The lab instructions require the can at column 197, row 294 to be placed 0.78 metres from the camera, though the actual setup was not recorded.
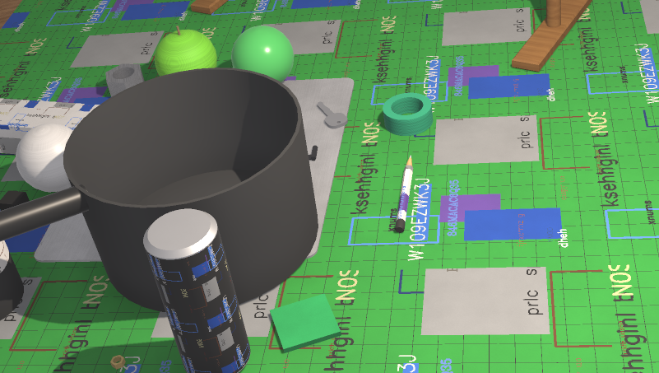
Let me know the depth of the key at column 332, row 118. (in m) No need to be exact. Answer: 1.04 metres.
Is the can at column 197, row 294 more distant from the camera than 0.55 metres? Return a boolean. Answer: True
